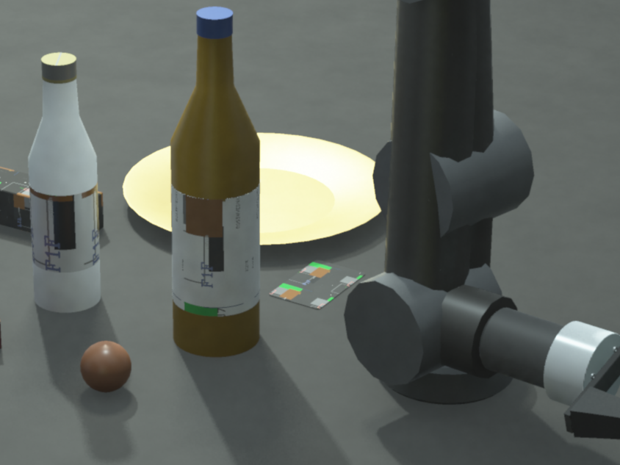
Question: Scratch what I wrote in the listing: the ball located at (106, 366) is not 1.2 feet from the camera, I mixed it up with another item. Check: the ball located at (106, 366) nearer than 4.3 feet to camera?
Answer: No

